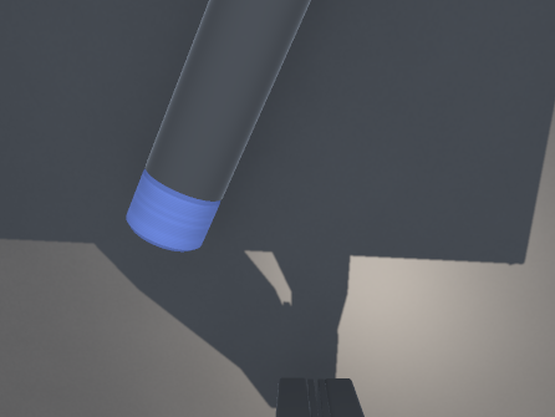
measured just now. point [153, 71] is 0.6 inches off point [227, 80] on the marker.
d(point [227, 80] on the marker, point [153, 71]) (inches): 0.6
